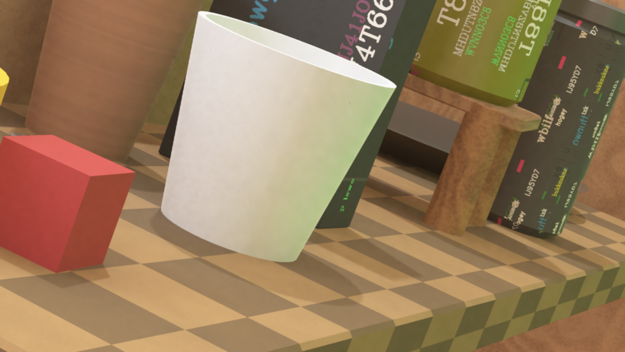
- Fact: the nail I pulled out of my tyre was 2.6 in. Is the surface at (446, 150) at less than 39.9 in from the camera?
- no
